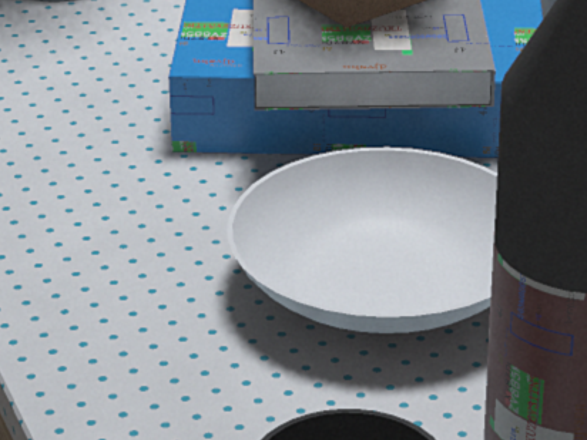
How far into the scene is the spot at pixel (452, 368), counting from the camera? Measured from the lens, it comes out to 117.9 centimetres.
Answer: 117.9 centimetres from the camera.
